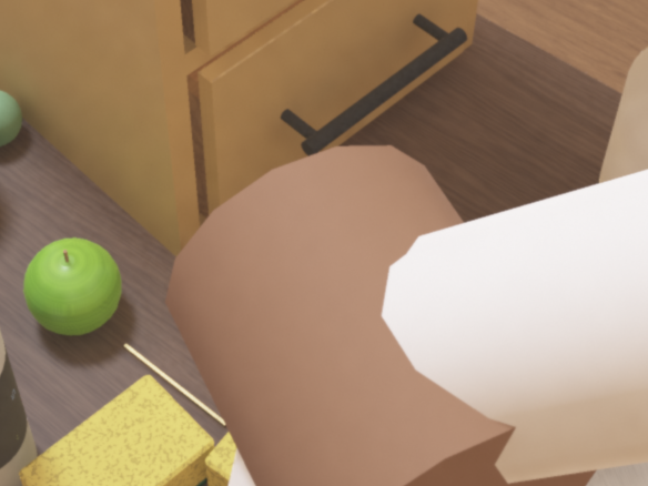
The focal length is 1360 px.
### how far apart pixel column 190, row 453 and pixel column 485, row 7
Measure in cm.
152

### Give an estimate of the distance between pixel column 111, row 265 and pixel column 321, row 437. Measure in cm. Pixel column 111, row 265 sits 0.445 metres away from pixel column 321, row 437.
44.5

